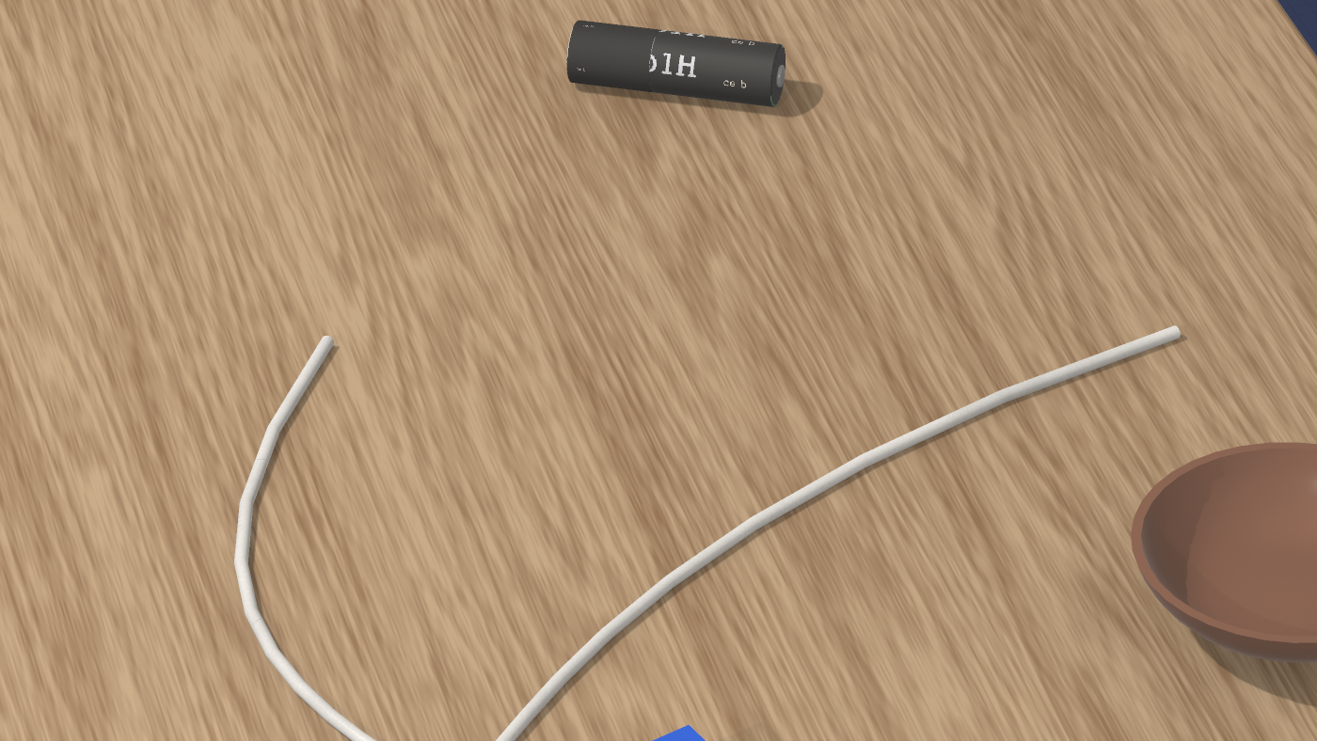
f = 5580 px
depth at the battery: 1.84m
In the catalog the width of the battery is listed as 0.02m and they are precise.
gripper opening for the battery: 0.02m
